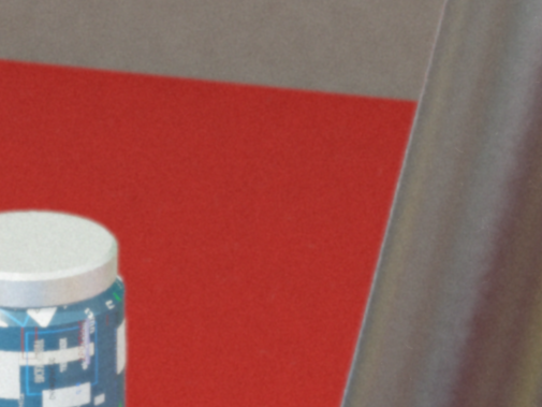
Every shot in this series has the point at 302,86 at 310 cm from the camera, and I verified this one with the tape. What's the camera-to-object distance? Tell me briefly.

Depth: 310 cm.

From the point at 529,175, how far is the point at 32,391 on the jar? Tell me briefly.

Straight line: 42.8 cm.

